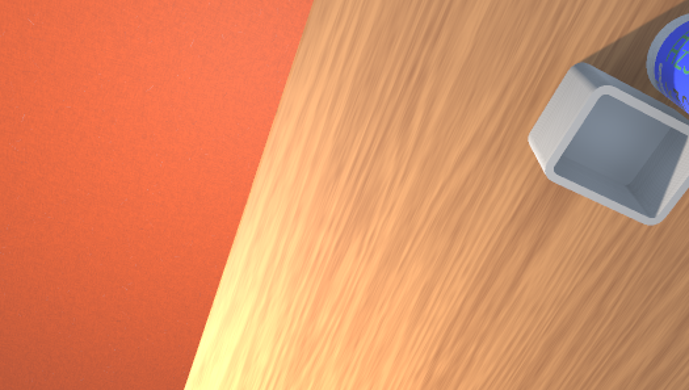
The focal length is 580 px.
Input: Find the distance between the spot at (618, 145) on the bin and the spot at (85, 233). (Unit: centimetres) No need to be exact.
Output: 119 centimetres
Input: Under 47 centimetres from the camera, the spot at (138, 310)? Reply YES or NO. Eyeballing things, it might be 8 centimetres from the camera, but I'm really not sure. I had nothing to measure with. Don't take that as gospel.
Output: NO
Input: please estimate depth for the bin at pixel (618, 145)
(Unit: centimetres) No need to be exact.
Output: 43 centimetres
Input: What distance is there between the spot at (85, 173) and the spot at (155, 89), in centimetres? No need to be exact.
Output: 25 centimetres
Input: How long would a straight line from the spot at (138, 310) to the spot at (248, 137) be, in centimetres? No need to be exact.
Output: 52 centimetres
